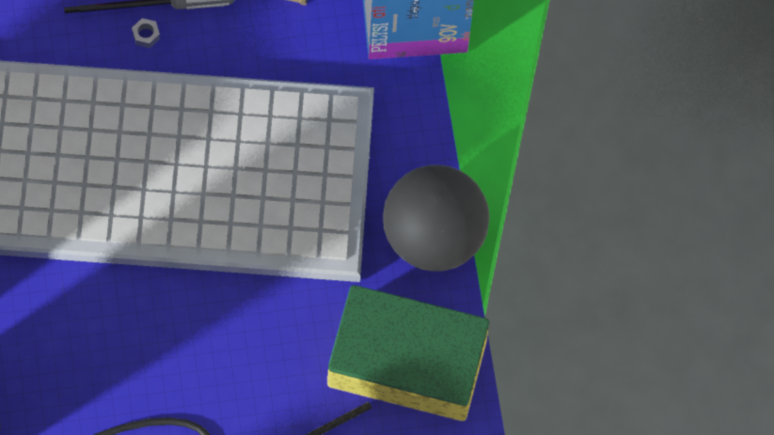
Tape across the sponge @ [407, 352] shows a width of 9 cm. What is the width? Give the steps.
Actual size = 9.0 cm, as given
No estimate is needed, so the answer is 9.0 cm.
